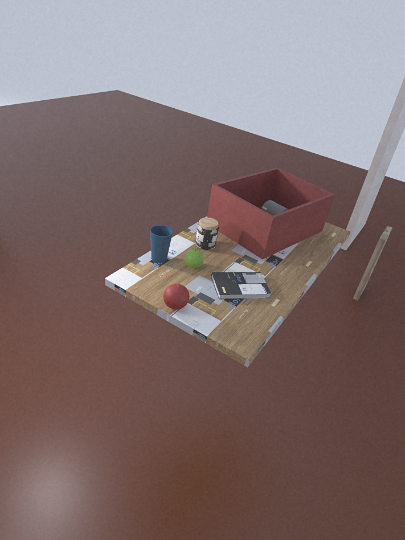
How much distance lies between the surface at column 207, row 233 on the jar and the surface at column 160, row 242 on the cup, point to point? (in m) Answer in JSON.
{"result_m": 0.19}
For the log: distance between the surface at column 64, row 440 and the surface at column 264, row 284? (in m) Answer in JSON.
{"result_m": 1.11}
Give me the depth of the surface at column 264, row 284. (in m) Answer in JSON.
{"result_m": 1.31}
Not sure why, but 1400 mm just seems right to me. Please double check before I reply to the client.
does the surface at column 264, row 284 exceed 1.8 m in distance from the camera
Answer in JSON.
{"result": false}
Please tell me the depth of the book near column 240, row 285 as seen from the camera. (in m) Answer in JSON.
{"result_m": 1.28}
